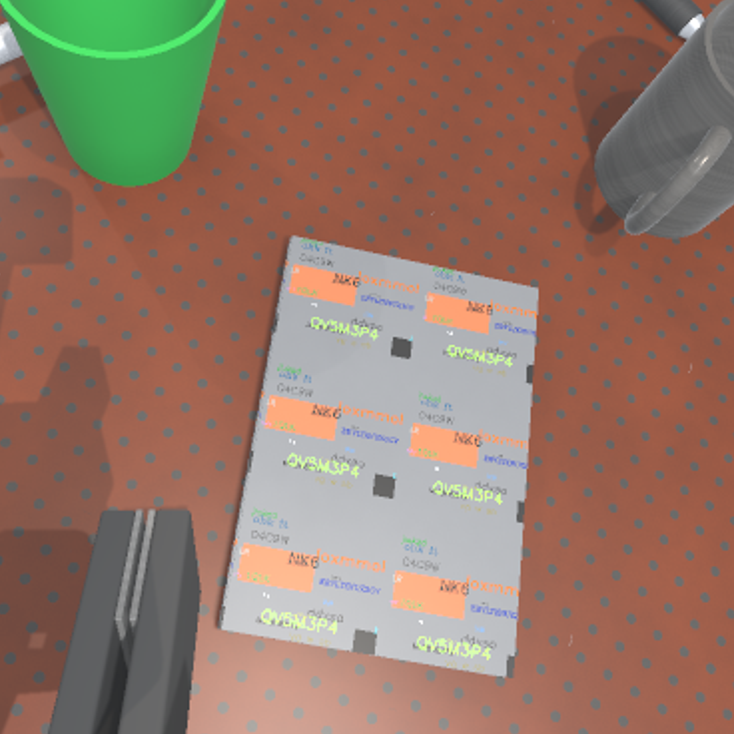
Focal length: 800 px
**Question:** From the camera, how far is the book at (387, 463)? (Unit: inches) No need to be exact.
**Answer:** 14

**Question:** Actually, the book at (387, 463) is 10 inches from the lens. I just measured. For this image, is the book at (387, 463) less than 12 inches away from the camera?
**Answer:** Yep.

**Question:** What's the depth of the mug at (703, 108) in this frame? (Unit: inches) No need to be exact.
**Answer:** 10

